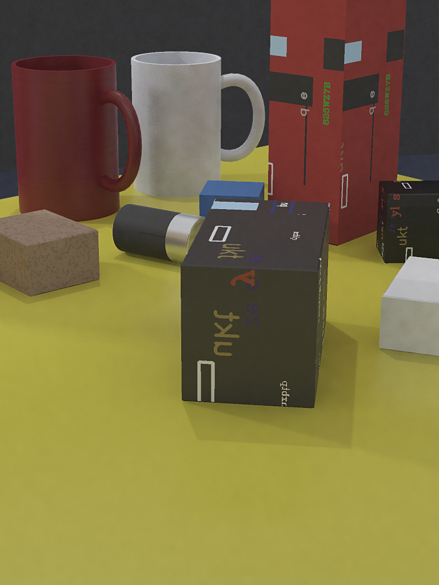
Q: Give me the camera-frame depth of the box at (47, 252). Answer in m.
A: 0.737 m
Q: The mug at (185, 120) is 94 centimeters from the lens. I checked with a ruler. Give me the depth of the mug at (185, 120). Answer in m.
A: 0.94 m
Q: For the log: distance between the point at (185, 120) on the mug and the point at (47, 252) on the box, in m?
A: 0.245 m
